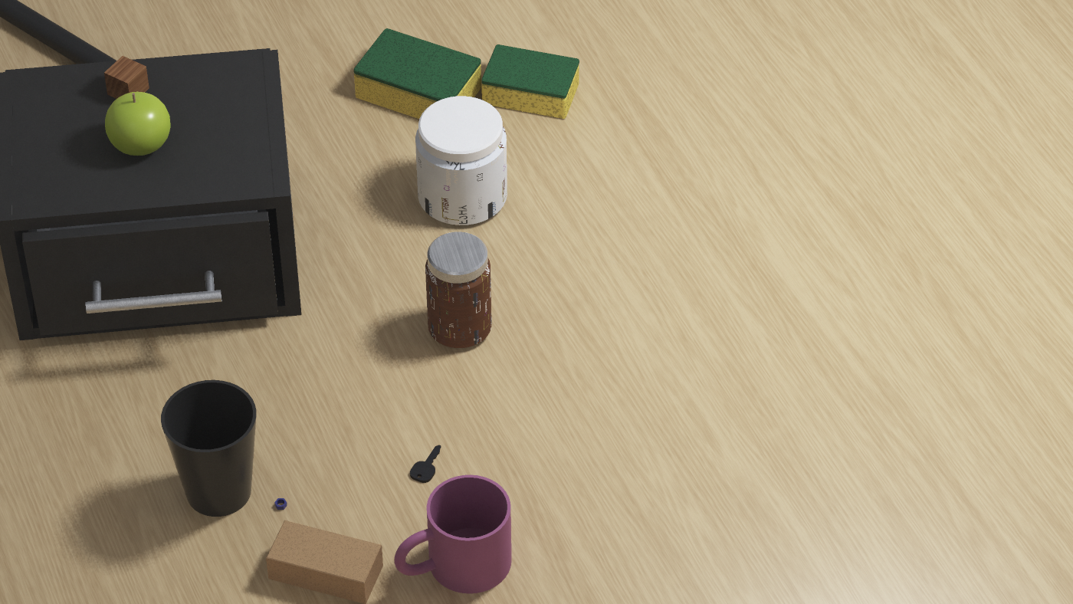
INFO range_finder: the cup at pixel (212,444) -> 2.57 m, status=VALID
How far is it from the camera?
2.57 m
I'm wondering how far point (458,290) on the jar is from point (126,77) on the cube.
0.38 m
